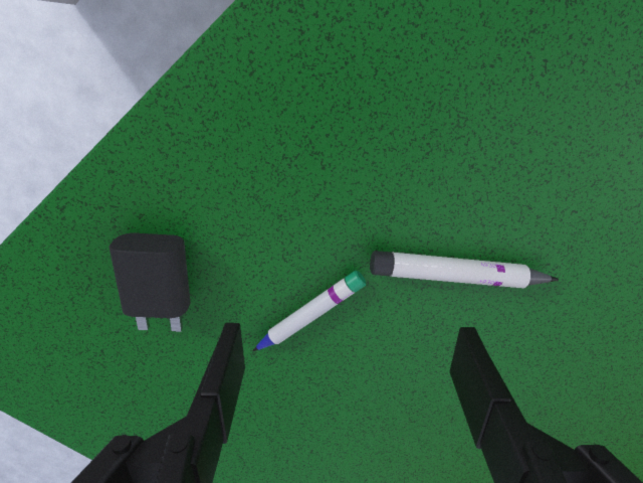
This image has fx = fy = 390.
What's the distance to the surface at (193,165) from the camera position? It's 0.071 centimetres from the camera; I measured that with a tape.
It looks closer to 22.1 centimetres, so I'd double-check that 0.071 centimetres.
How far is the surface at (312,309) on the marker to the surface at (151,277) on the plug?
10.2 centimetres
